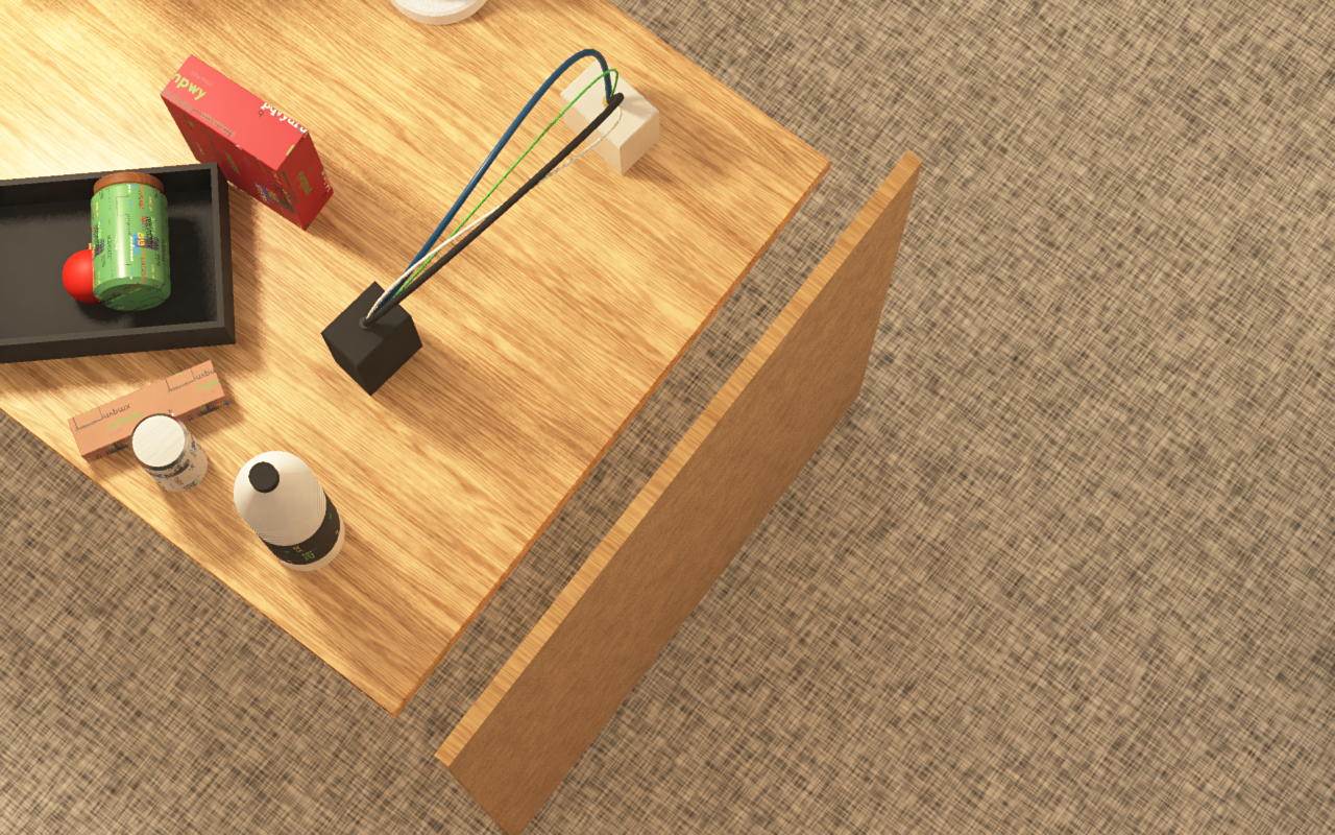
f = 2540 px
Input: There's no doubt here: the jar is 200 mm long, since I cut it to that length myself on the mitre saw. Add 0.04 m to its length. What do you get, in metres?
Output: 0.24
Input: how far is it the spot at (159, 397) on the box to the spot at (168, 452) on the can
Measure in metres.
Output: 0.15
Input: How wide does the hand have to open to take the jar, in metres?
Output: 0.11
